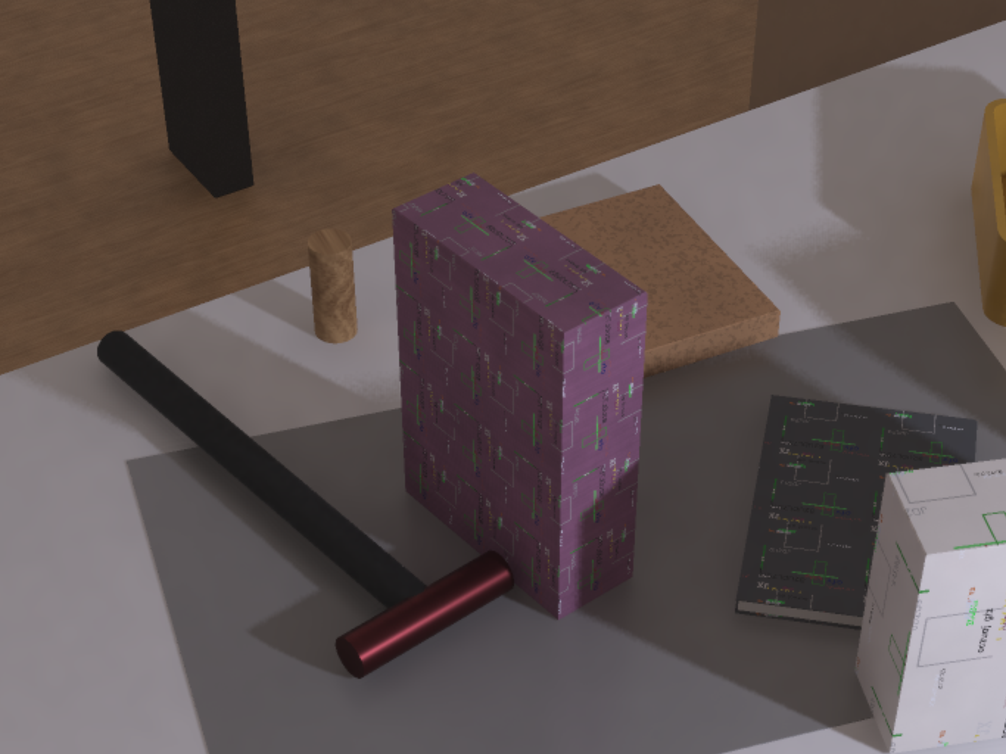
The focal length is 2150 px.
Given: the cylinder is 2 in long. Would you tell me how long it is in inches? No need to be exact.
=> 2
